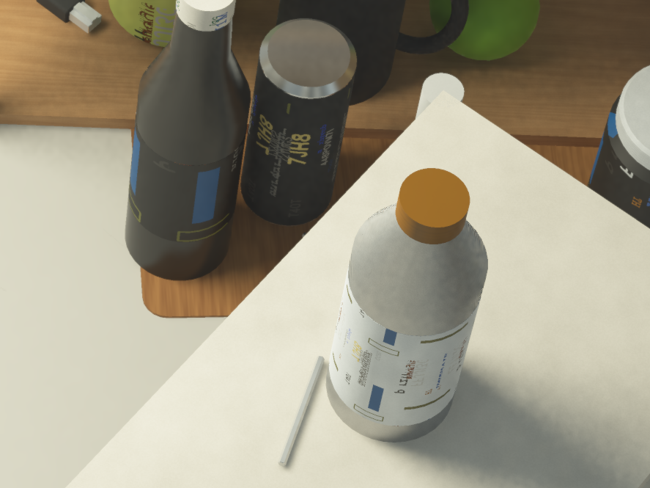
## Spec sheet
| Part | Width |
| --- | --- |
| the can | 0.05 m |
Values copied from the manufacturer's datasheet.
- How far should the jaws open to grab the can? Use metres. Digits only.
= 0.05
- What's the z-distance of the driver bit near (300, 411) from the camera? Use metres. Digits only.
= 1.41
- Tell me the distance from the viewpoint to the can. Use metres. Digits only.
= 1.69
